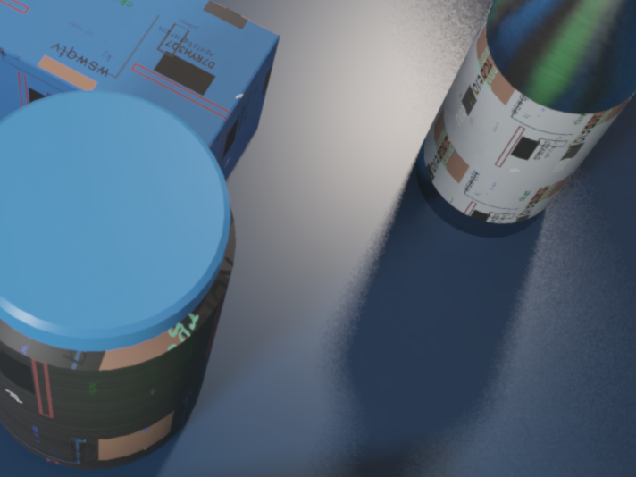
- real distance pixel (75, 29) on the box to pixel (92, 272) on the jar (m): 0.15
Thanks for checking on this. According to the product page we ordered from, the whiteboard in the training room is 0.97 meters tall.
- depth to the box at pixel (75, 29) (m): 0.46
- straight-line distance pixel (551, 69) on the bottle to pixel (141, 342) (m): 0.17
